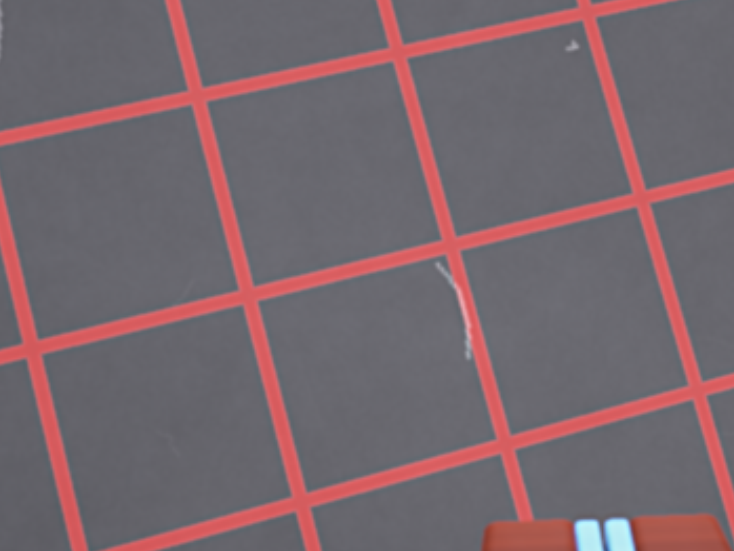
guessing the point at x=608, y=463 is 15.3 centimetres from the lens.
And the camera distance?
Around 12.7 centimetres.
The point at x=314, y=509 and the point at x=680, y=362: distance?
Around 4.8 centimetres.
